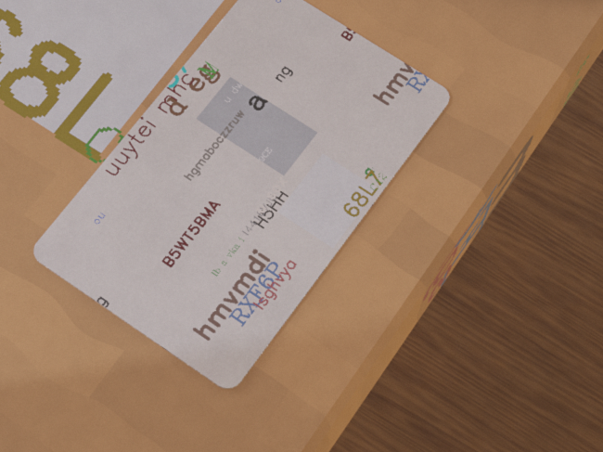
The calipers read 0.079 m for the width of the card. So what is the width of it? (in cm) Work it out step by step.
True size = 7.9 cm, as given
No estimate is needed, so the answer is 7.9 cm.
